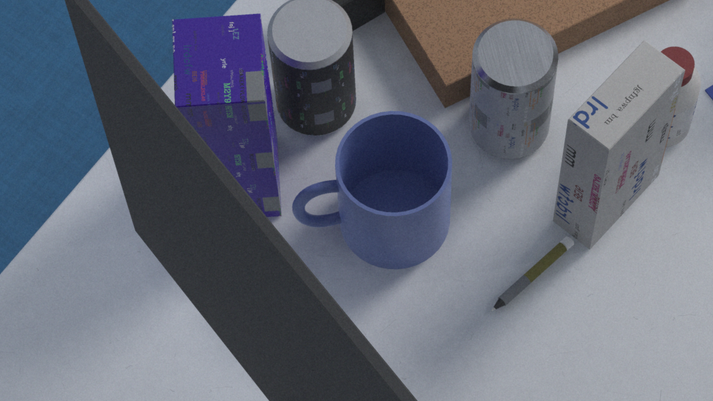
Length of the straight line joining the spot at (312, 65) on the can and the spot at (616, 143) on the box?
approx. 9.8 inches
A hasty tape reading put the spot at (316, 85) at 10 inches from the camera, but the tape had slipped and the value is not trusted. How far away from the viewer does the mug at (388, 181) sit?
approx. 64.9 inches
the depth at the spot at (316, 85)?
approx. 62.6 inches
